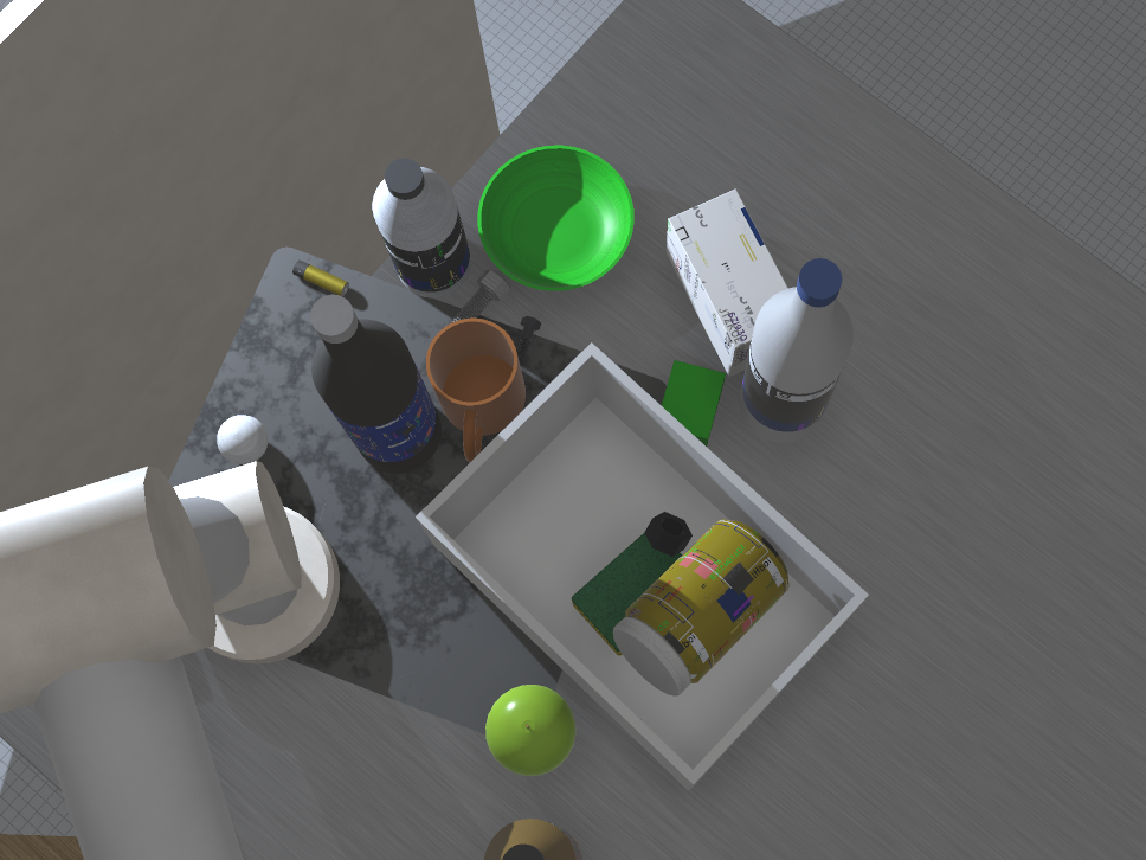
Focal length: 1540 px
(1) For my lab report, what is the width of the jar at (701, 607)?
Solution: Just about 0.08 metres.
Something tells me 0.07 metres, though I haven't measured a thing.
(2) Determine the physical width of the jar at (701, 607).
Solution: 0.08 metres
